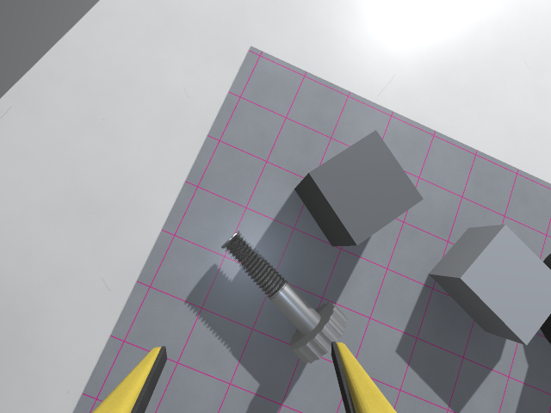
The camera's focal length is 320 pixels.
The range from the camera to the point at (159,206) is 0.216 m.
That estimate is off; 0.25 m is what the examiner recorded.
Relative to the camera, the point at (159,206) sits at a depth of 0.25 m.
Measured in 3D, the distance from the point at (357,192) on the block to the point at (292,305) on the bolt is 0.089 m.
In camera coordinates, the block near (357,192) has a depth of 0.209 m.
